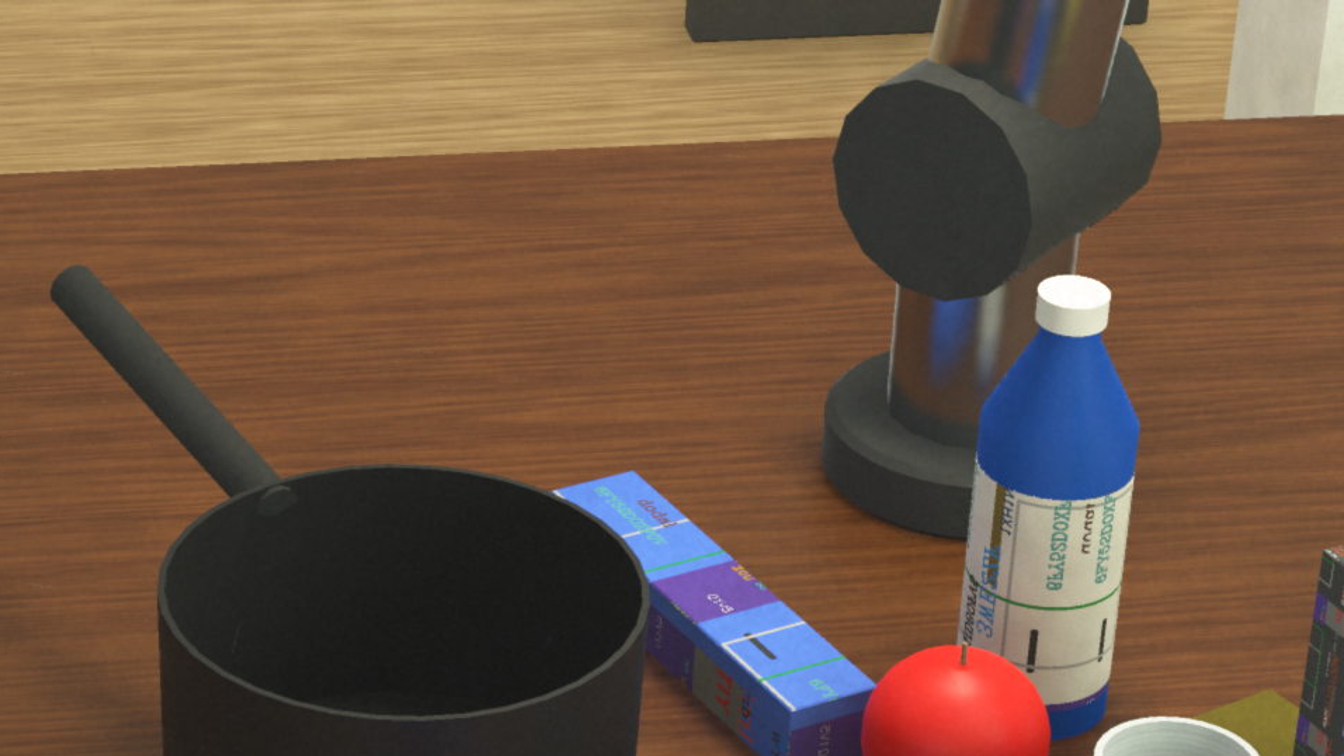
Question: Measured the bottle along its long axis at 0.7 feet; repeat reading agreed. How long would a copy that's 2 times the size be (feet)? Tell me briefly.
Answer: Going by the figure you gave, it's 1.4 feet.

